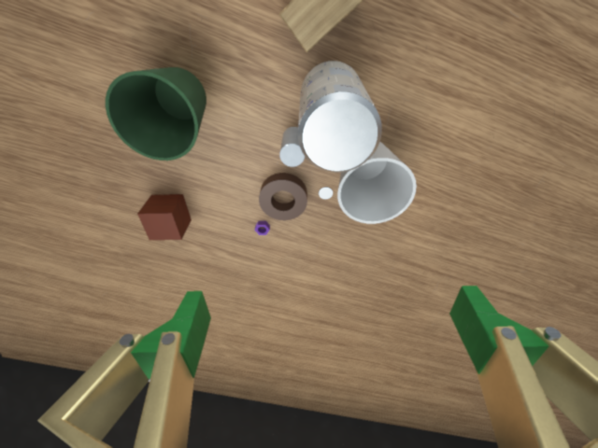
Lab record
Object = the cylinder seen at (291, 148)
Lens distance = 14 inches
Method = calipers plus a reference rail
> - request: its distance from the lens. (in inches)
14 inches.
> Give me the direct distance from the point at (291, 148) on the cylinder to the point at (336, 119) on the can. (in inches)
Around 4.3 inches.
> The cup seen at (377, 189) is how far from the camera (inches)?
Around 16.4 inches.
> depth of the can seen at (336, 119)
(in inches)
Around 10 inches.
